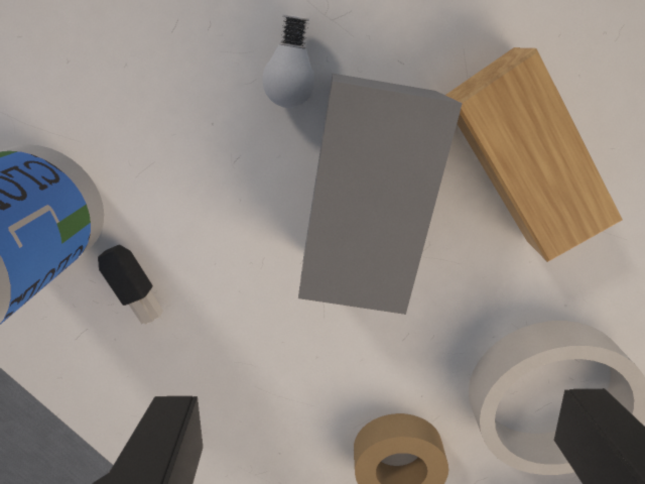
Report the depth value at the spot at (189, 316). 27.1 centimeters
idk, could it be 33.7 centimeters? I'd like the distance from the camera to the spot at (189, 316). 27.1 centimeters
